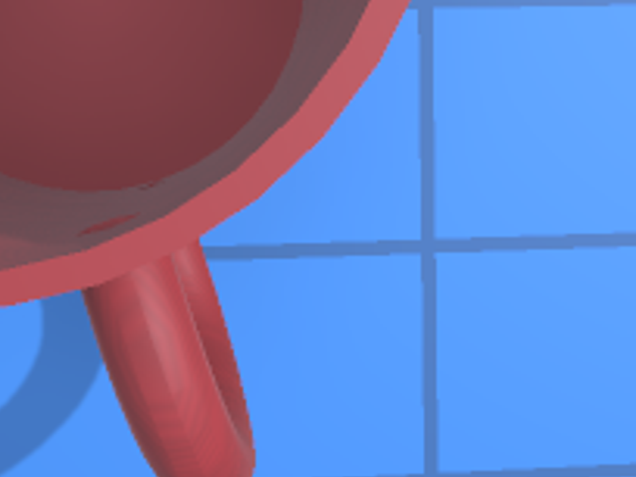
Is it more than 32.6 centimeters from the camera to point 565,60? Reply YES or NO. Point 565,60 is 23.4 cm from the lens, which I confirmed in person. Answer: NO.
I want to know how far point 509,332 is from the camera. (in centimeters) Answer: Depth: 23.9 centimeters.
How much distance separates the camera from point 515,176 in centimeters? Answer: 23.6 centimeters.
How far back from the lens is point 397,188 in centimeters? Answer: The camera is 23.3 centimeters from point 397,188.
